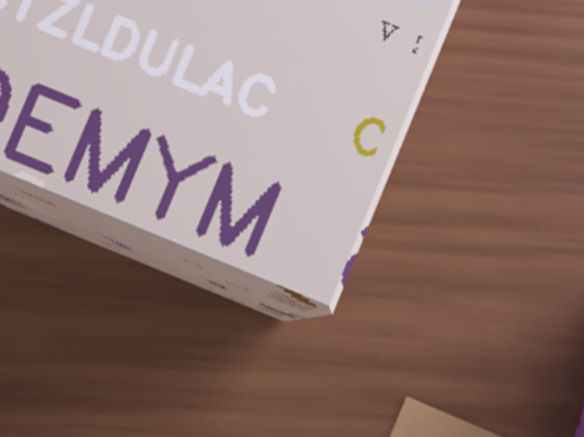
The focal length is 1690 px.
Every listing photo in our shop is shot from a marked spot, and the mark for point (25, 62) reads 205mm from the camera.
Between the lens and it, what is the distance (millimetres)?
205
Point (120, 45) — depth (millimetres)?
206
